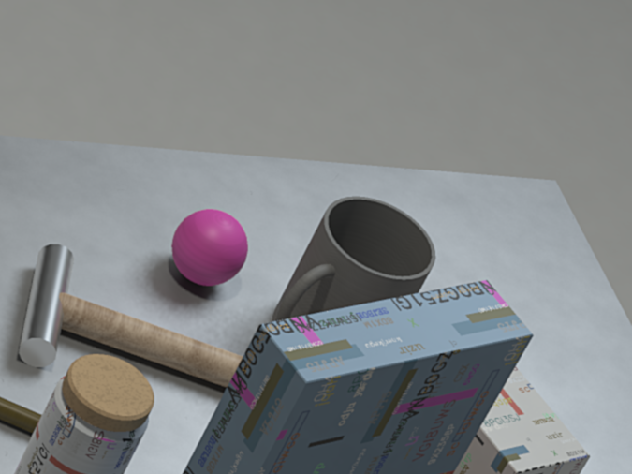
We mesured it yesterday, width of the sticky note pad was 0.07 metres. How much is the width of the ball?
About 0.06 metres
